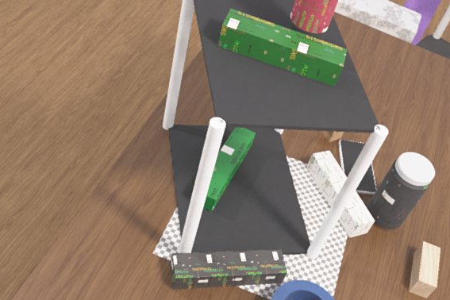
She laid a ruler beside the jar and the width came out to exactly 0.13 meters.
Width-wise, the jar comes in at 0.13 meters.
